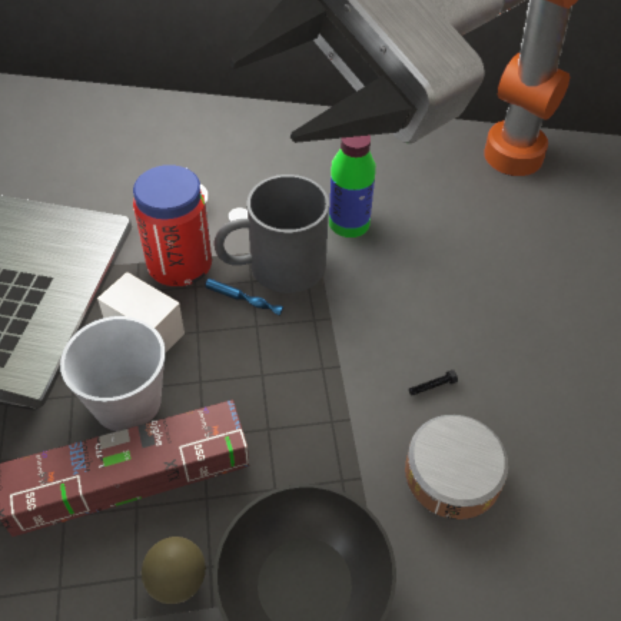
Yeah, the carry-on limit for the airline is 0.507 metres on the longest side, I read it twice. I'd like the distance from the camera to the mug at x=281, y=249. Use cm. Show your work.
True size ~ 9.1 cm
Endpoints: (248, 209), (325, 255)
Size in pixels = sqrt((325 - 248)**2 + (255 - 209)**2) = 90 px
Focal length ~ 770 px
Depth = focal length * true size / size in pixels = 770 * 9.1 / 90 = 77.9 cm
